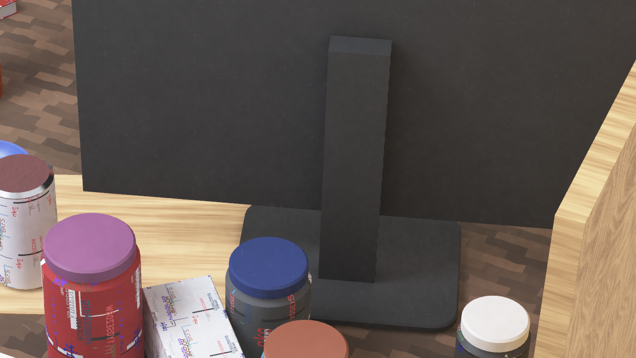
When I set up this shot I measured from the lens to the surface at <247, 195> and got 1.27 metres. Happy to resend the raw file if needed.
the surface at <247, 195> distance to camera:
1.27 metres.
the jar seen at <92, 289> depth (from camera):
1.14 metres.
